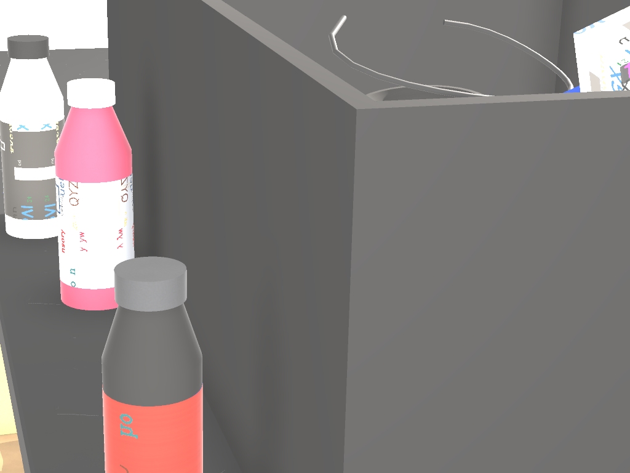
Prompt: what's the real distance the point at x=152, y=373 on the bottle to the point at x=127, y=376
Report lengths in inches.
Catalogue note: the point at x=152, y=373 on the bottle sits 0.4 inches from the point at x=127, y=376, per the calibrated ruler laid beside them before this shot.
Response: 0.4 inches.

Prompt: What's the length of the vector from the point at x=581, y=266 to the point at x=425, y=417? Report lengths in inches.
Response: 3 inches.

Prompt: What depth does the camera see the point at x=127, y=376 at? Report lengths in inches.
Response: 19.6 inches.

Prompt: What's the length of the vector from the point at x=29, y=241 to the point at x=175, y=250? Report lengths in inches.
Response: 8.5 inches.

